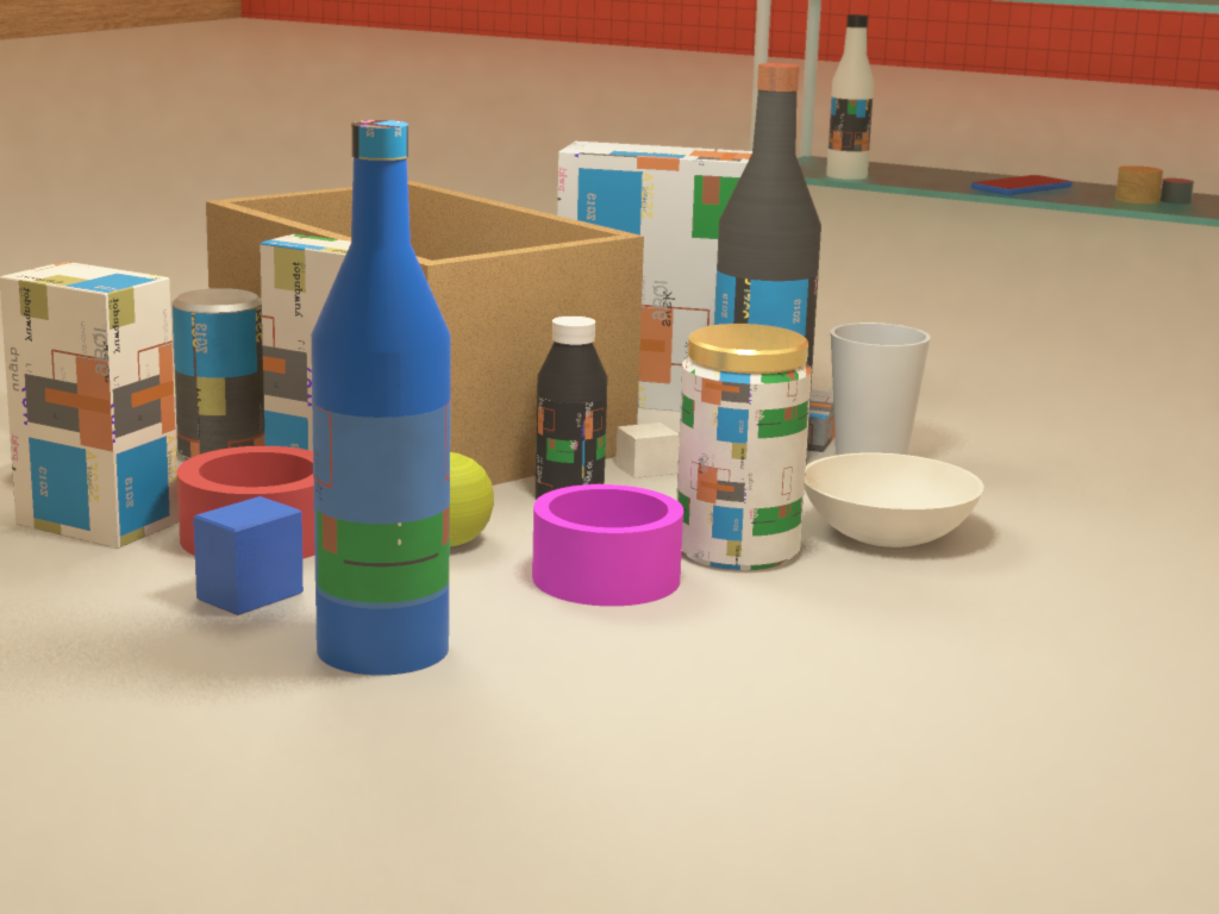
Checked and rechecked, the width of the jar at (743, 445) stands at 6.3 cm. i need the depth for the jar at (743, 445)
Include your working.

Actual span ≈ 6.3 cm (as stated)
Edge pixels: (679, 443), (806, 450)
Apparent span = √((806 − 679)² + (450 − 443)²) = 127 px
Focal length ≈ 1900 px
Distance = focal length × actual span / apparent span = 1900 × 6.3 / 127 = 94.3 cm
